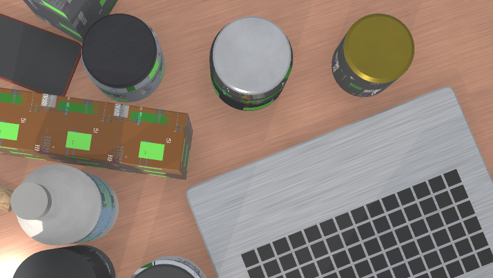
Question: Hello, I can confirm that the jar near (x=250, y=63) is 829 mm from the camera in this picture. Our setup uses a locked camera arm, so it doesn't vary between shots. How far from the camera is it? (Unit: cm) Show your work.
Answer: Depth = 82.9 cm (given)
Answer: 82.9 cm
